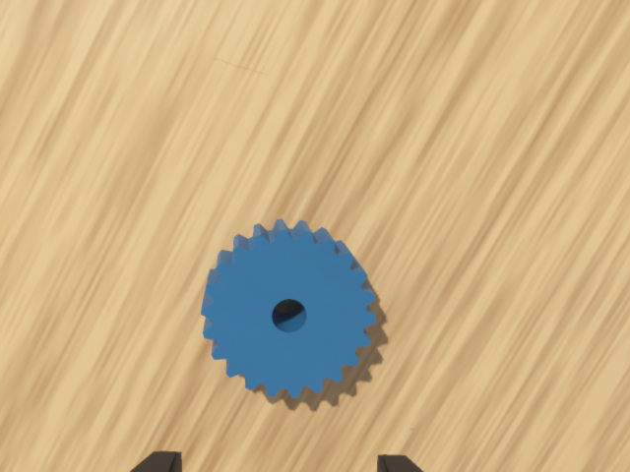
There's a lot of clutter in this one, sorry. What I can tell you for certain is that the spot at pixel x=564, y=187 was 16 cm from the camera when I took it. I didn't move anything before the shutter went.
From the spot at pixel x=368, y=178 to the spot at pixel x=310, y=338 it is 4 cm.
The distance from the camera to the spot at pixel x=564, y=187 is 16 cm.
